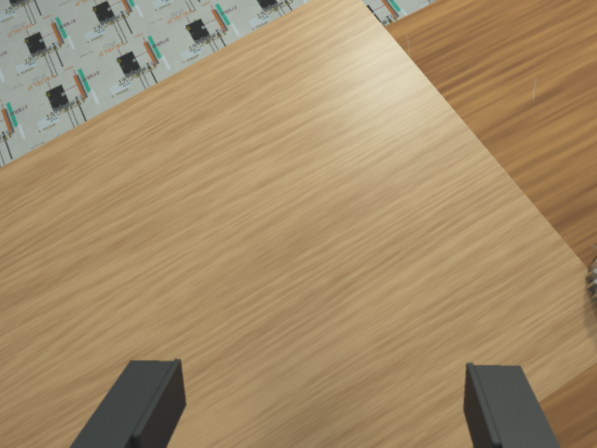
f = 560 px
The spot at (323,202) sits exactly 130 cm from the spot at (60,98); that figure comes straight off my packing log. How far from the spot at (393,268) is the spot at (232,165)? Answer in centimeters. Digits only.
10.1
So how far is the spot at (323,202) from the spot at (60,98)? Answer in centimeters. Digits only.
130
